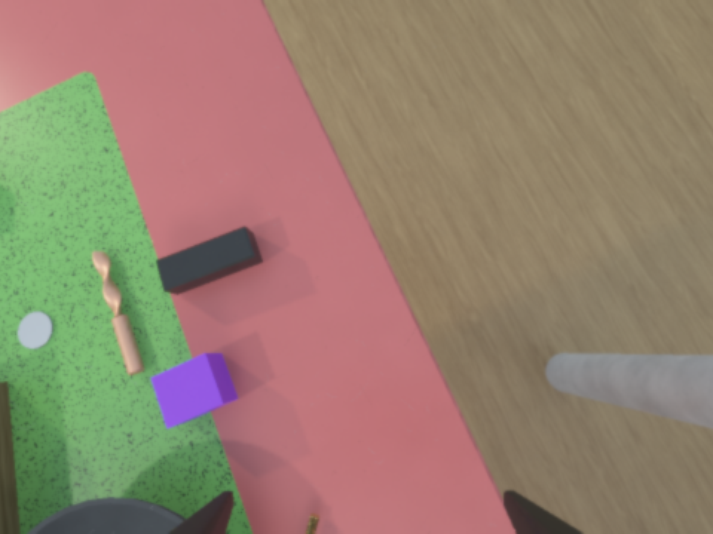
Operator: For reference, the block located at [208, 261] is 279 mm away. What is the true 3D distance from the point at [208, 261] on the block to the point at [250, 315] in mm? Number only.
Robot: 45
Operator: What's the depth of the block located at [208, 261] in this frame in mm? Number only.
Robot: 279
